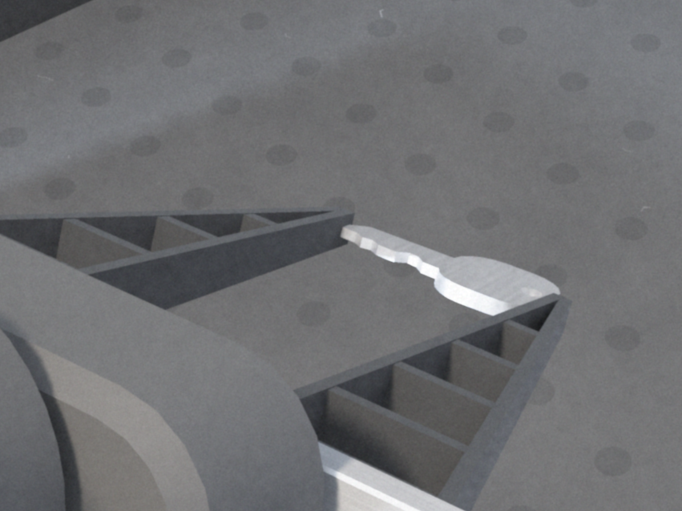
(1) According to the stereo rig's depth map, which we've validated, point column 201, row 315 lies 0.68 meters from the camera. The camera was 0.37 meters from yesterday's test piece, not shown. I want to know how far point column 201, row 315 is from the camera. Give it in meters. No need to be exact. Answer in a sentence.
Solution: The depth is 0.68 meters.
